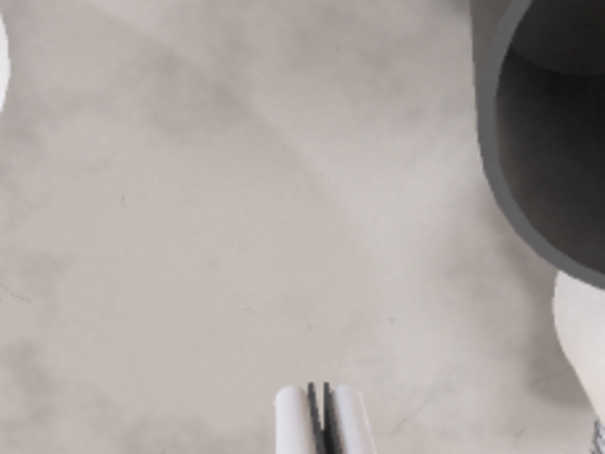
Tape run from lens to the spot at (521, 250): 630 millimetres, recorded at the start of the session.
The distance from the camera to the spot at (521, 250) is 630 millimetres.
